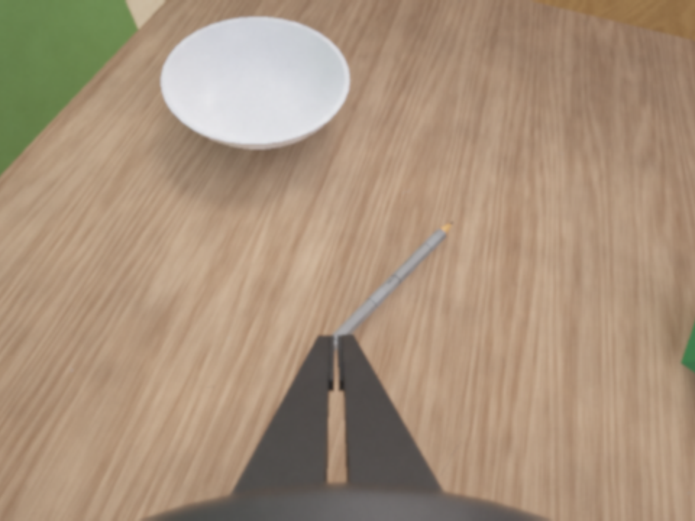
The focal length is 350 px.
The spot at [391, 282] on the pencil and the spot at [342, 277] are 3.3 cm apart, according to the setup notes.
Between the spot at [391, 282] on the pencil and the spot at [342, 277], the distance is 3.3 cm.
